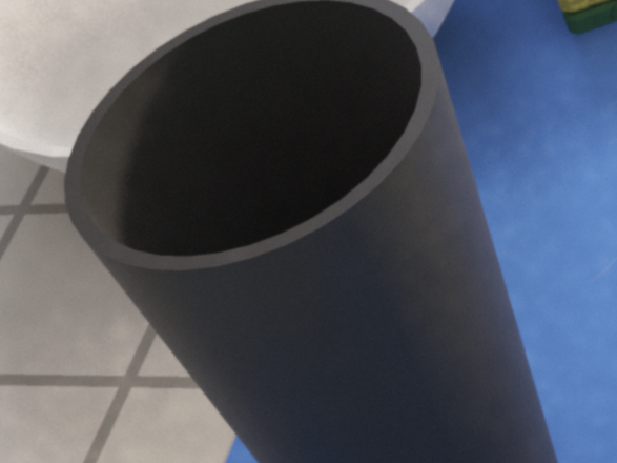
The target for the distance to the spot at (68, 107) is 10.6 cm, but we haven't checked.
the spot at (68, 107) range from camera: 55.1 cm.
